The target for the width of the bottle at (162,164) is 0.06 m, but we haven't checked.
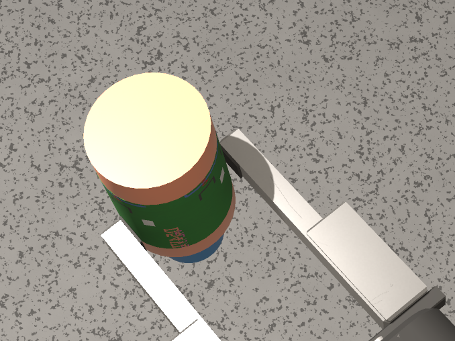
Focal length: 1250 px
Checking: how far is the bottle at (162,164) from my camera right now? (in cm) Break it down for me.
Physical span ≈ 4.7 cm
Opposite edges: (105, 188), (222, 149)
Apparent span = √((222 − 105)² + (188 − 149)²) = 123 px
Depth = focal length × physical span ÷ apparent span = 1250 × 4.7 ÷ 123 = 47.8 cm
